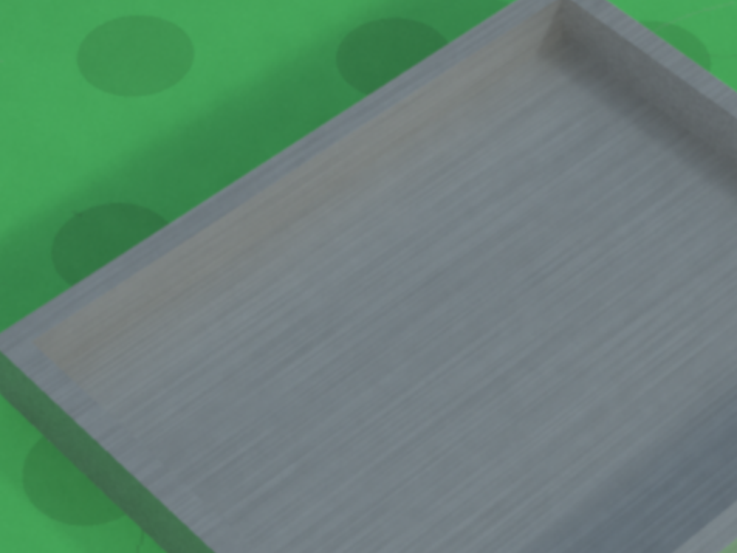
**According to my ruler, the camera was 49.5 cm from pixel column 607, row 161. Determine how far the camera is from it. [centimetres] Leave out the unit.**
49.5

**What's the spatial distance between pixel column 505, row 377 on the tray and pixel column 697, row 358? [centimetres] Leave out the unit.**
3.4

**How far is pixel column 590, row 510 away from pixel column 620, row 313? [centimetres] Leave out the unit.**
4.4

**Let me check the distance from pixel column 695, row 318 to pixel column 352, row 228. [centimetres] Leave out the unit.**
6.6

